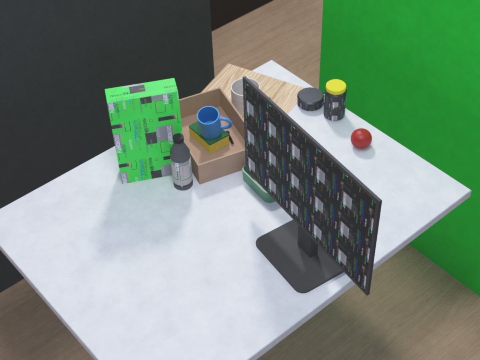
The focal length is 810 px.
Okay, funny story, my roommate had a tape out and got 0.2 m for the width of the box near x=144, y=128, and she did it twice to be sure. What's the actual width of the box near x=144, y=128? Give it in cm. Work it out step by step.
True size ≈ 20.0 cm, as given
No estimate is needed, so the answer is 20.0 cm.
